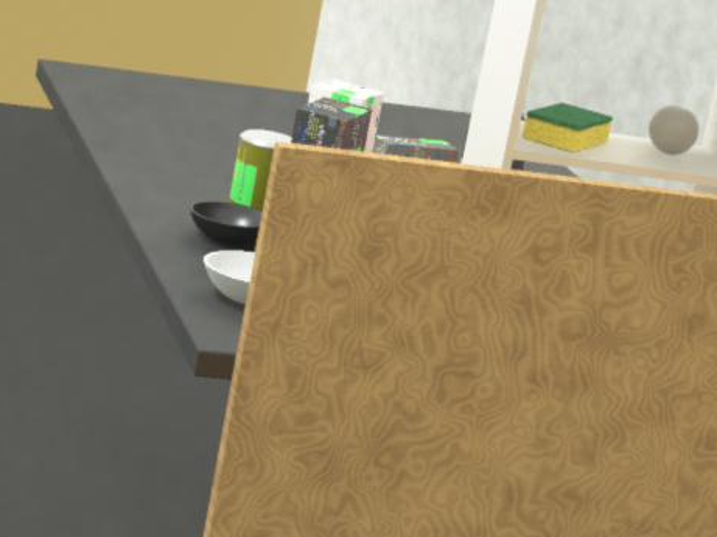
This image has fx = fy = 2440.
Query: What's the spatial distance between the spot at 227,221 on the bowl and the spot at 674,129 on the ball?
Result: Looks like 1.9 ft.
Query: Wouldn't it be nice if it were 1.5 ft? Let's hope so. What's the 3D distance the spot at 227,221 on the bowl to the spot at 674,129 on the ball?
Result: 1.9 ft
